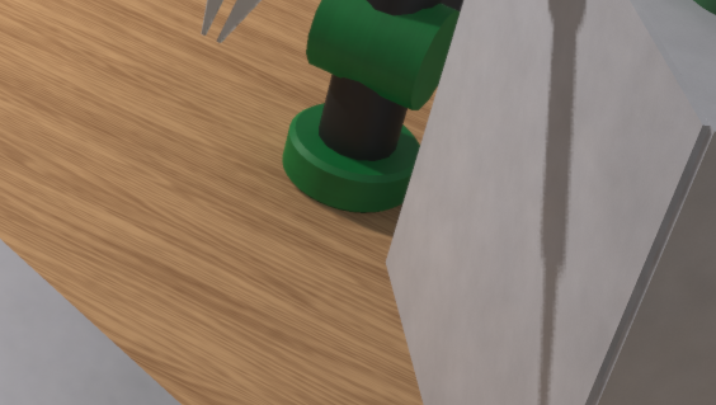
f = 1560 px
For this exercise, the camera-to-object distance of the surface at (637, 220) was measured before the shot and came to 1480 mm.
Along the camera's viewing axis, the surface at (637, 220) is 1480 mm out.
